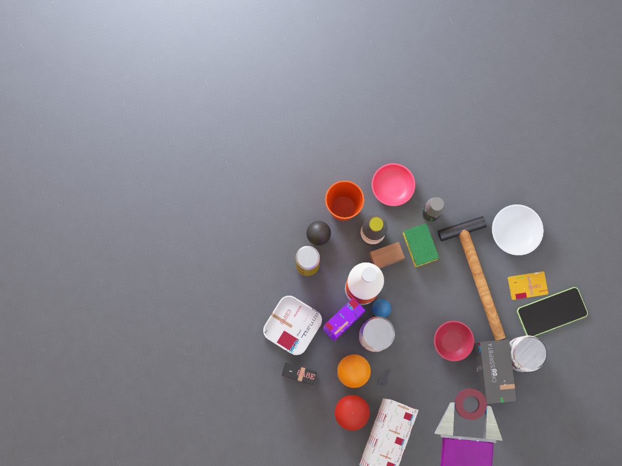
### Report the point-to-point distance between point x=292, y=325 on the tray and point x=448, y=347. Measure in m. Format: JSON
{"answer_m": 0.36}

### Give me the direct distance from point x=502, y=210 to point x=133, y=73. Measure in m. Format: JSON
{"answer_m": 0.92}

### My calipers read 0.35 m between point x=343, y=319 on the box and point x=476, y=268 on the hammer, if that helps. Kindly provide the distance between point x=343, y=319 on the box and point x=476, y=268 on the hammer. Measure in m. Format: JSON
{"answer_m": 0.35}

